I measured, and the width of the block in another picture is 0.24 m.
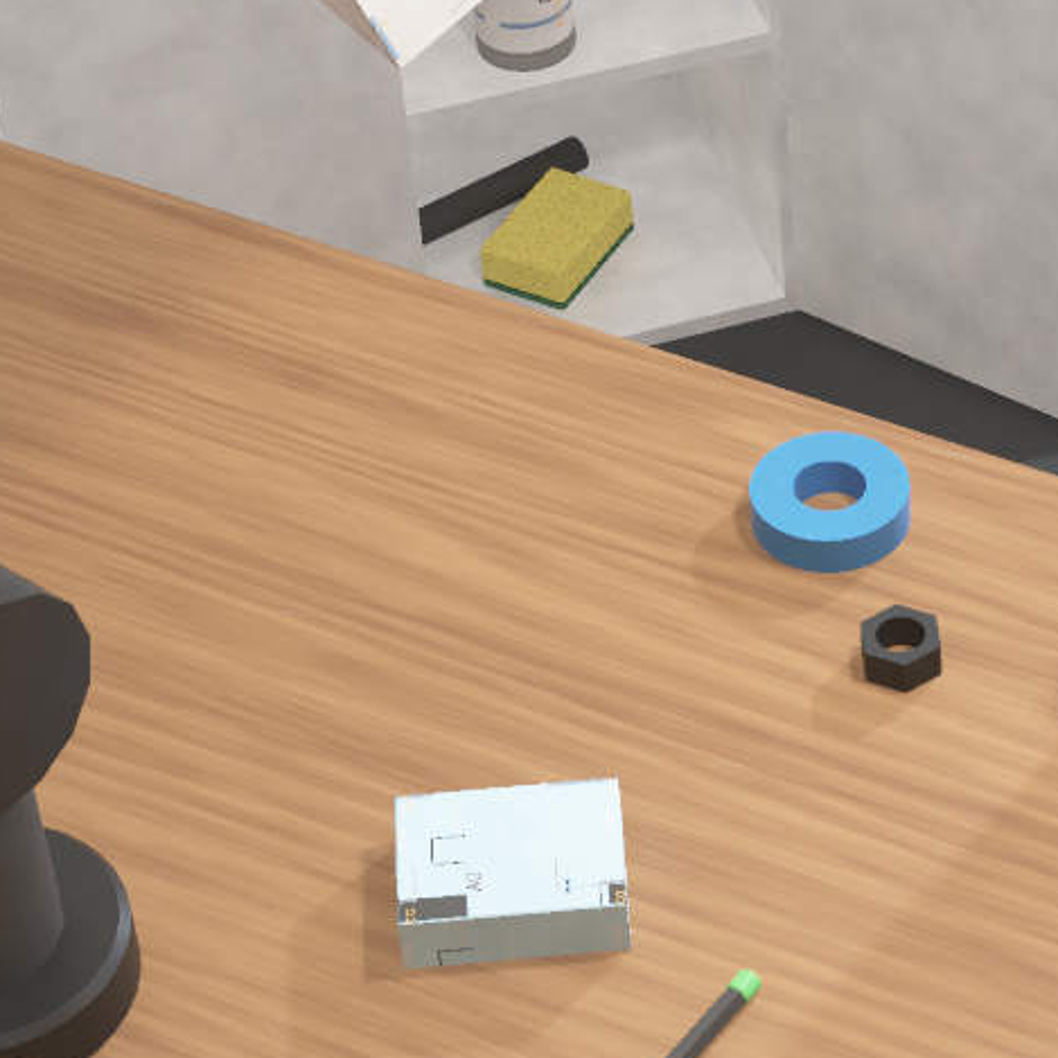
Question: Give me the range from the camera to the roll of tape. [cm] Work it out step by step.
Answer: Actual size ≈ 6.7 cm
Endpoints: (752, 508), (908, 496)
Size in the image = √((908 - 752)² + (508 - 496)²) = 156 px
Focal length ≈ 4450 px
Depth = focal length × actual size / size in the image = 4450 × 6.7 / 156 = 191.1 cm
